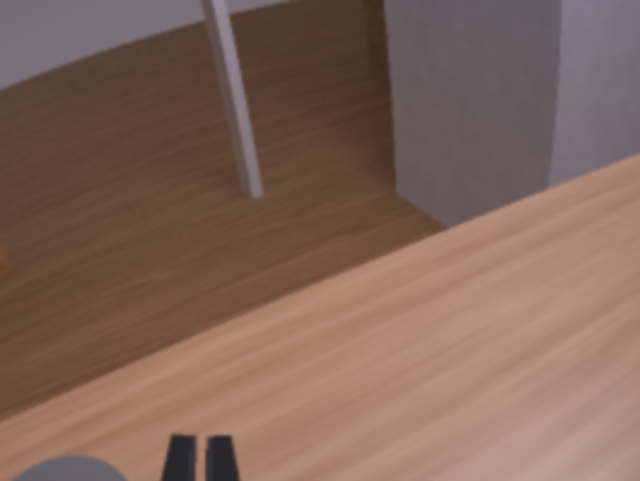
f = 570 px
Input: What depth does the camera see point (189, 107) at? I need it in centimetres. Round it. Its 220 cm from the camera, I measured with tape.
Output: 220
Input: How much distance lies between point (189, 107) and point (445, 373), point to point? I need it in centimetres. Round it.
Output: 216
